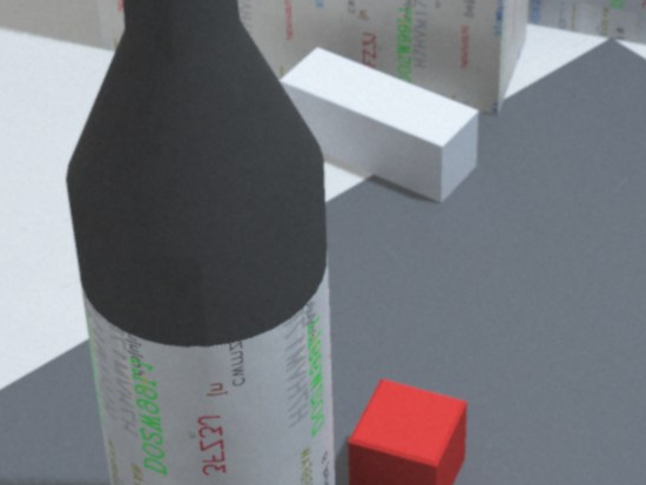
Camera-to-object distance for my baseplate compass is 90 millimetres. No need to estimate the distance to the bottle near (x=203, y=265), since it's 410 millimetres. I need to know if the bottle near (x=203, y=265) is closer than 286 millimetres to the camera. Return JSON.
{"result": false}
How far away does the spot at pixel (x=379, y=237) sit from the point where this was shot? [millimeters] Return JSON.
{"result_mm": 618}
